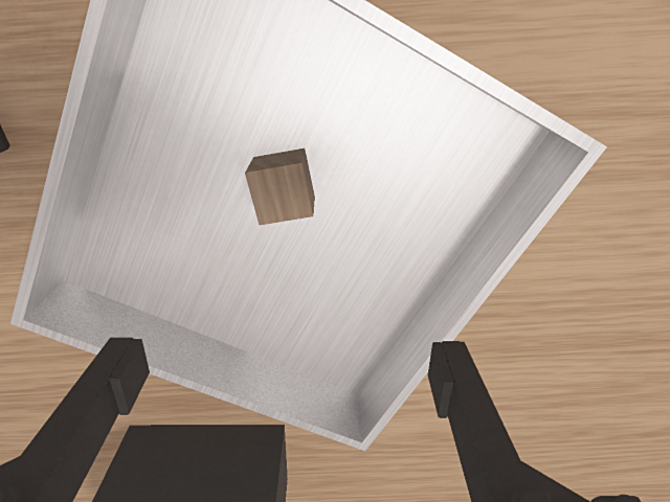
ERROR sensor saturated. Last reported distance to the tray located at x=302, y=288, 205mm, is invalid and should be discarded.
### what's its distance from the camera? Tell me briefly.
Around 273mm.

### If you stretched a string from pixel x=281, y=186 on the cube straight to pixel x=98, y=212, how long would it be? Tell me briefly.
About 109mm apart.

